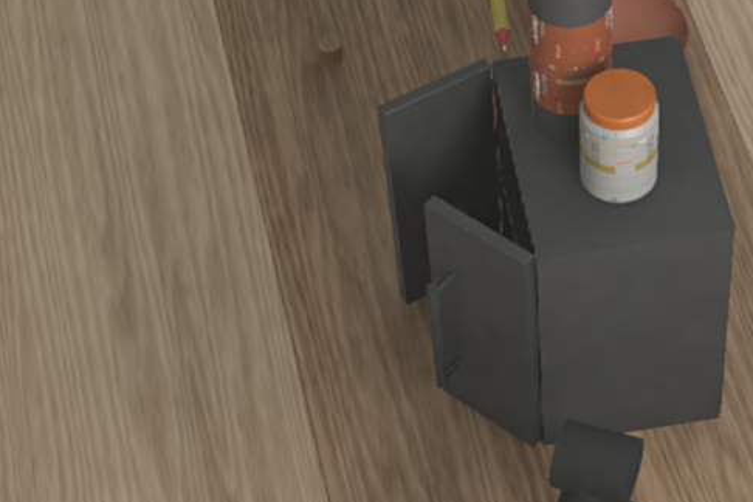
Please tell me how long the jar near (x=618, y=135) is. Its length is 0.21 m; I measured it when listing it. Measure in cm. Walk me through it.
Real size ≈ 21.0 cm (your figure)
So the length is 21.0 cm.
